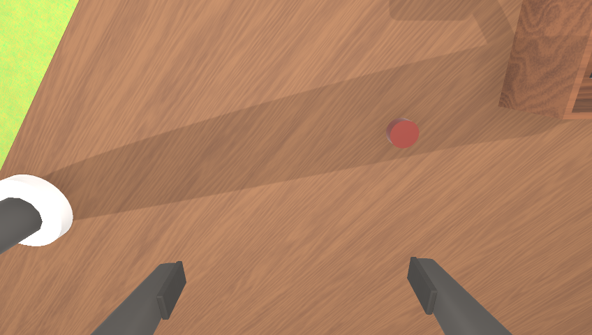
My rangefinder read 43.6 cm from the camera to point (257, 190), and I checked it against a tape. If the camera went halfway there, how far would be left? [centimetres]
21.8 cm.
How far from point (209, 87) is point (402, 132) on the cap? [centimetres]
27.9 cm.
